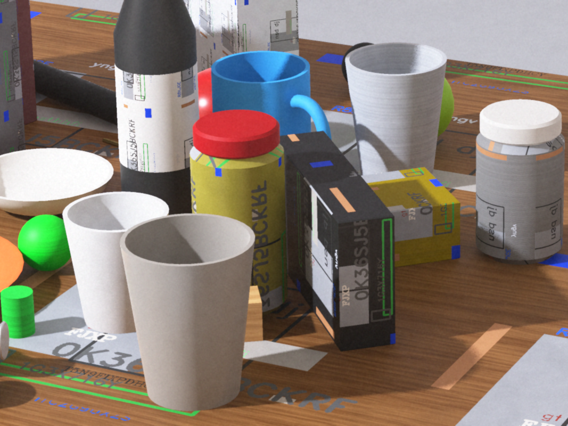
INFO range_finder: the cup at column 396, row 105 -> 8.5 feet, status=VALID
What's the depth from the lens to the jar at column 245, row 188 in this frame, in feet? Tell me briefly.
7.6 feet.
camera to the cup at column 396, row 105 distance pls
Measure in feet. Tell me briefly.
From what you told me, 8.5 feet.
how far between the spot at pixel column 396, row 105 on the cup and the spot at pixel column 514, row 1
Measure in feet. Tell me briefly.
Straight line: 12.9 feet.
